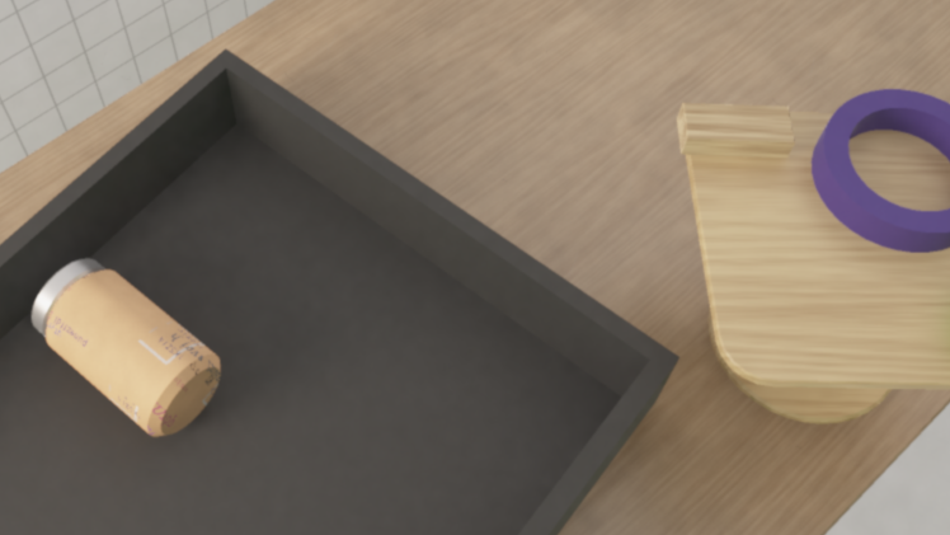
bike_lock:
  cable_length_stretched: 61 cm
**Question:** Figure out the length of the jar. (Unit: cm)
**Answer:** Estimated 13.4 cm.

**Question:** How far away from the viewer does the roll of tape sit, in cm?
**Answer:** It's roughly 66.1 cm from the lens.

